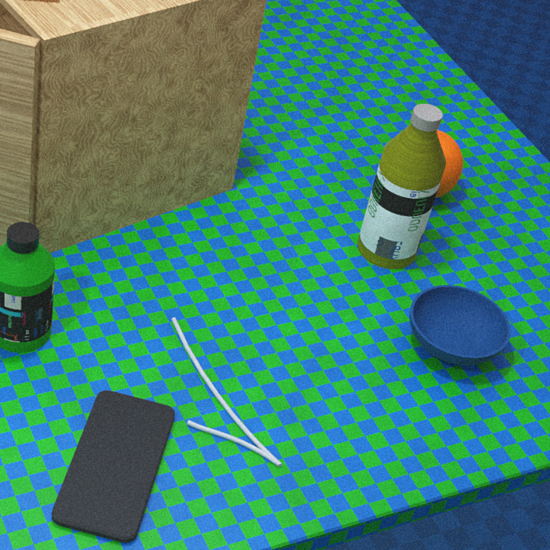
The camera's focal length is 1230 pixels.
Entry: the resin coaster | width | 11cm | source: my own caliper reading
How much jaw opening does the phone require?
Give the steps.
Distance ~ 111.0 cm
Edge pixels: (74, 452), (154, 478)
Size in the image = sqrt((154 - 74)**2 + (478 - 452)**2) = 84 px
True size = distance * size in the image / focal length = 111.0 * 84 / 1230 = 7.6 cm
